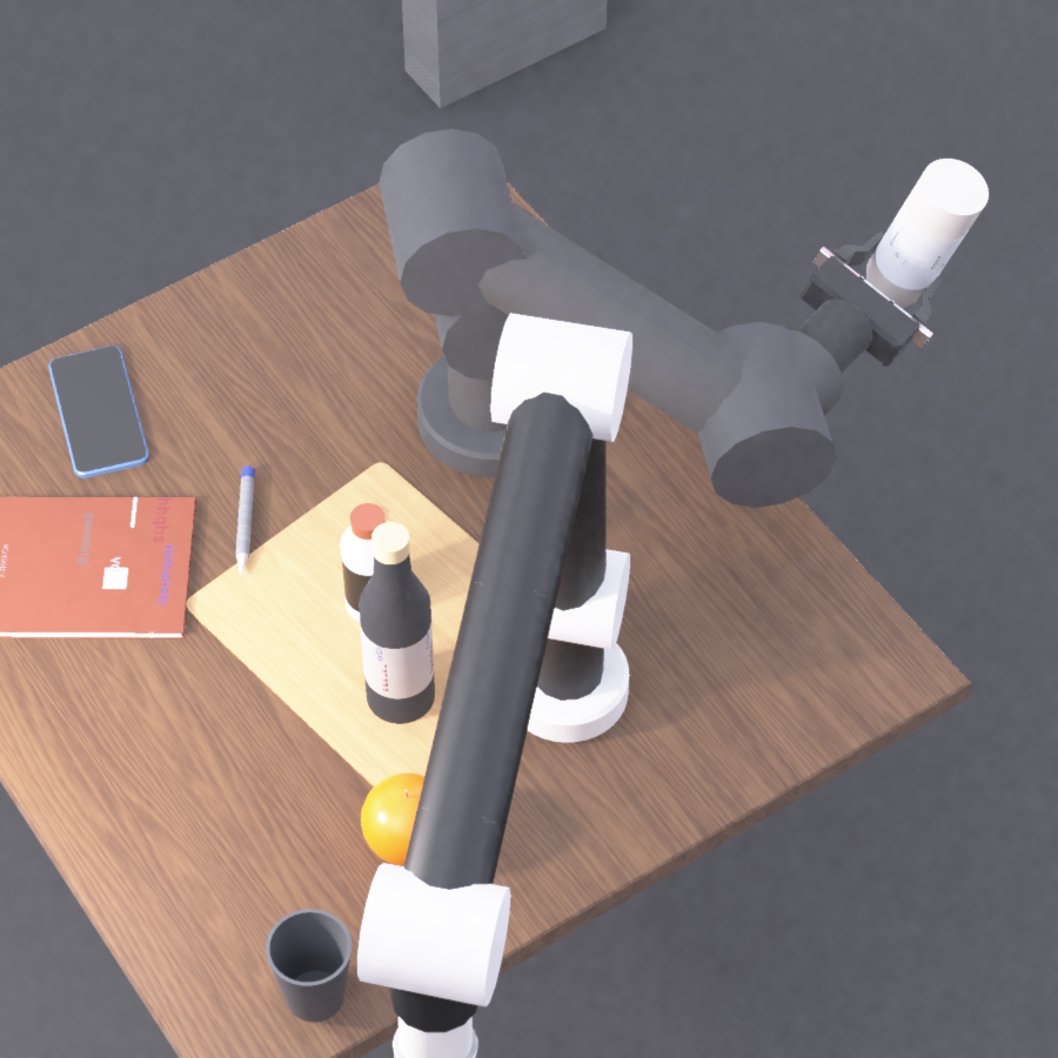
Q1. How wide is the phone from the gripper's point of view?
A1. 0.07 m, roughly.

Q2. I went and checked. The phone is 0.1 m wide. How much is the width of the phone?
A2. 0.1 m

